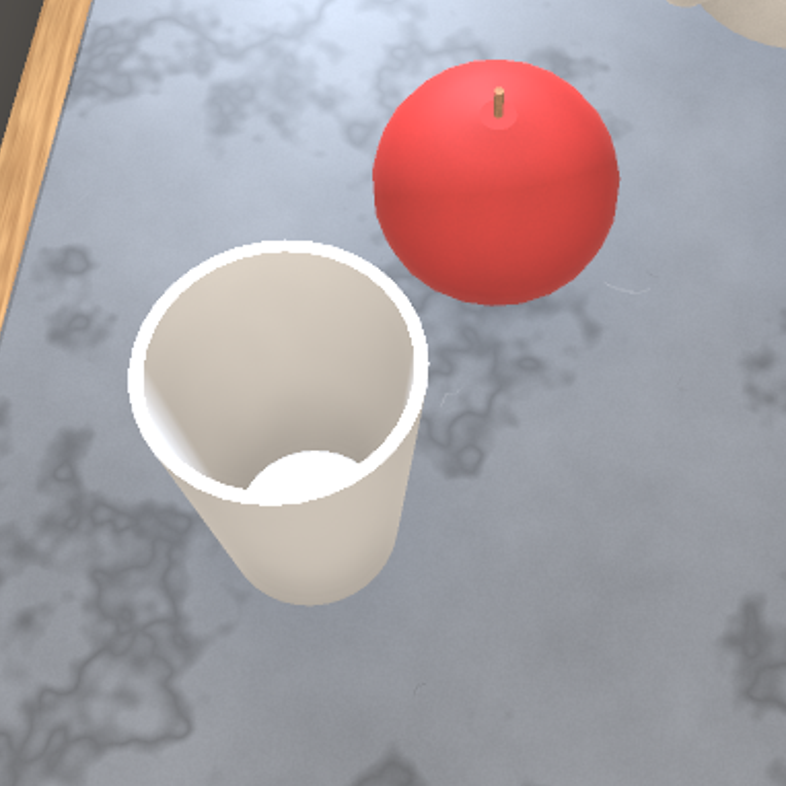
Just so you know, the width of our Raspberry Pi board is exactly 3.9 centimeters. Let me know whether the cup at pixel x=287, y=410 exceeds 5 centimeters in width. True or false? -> True.
